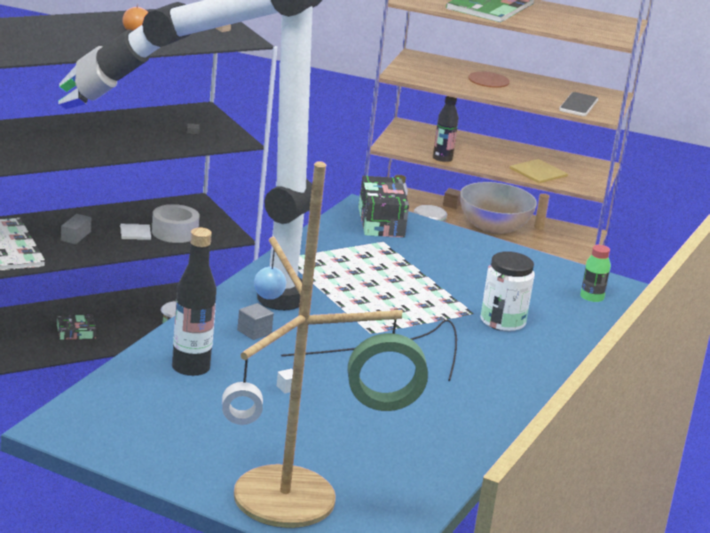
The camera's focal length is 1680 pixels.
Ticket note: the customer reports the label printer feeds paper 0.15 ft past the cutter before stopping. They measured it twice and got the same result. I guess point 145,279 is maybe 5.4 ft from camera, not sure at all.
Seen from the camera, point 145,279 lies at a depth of 14 ft.
